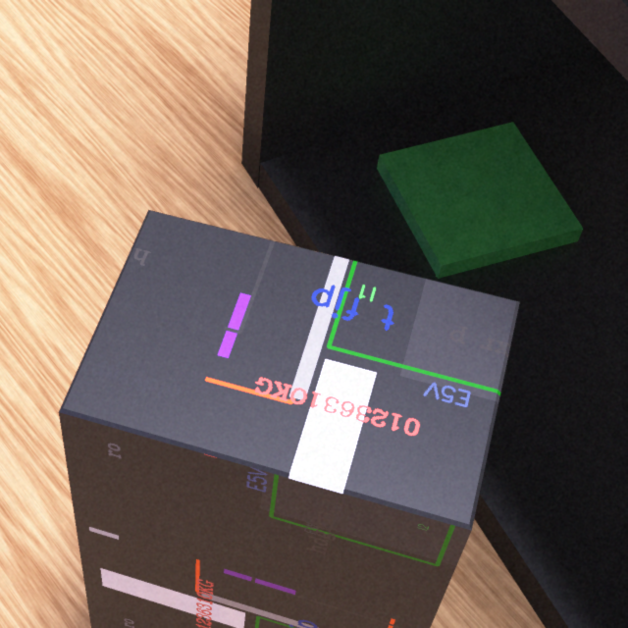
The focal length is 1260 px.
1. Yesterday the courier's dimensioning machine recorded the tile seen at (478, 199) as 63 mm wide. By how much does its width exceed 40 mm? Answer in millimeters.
23 mm
